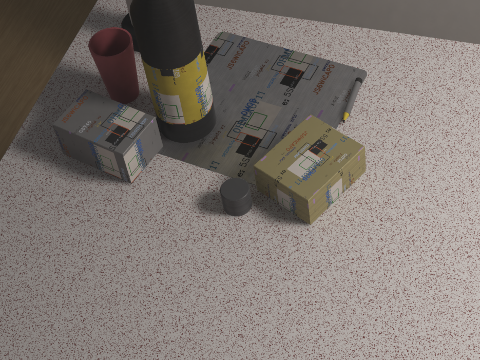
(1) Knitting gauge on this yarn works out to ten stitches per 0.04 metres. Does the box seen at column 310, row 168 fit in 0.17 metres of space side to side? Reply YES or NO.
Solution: YES.
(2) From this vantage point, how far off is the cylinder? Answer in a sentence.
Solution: The camera sees the cylinder at a depth of 1.43 metres.
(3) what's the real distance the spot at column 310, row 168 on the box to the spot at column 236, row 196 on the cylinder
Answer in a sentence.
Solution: Going straight from the spot at column 310, row 168 on the box to the spot at column 236, row 196 on the cylinder covers 0.11 metres.
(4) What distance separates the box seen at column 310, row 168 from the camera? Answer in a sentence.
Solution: The scene depth at the box seen at column 310, row 168 is 1.42 metres.
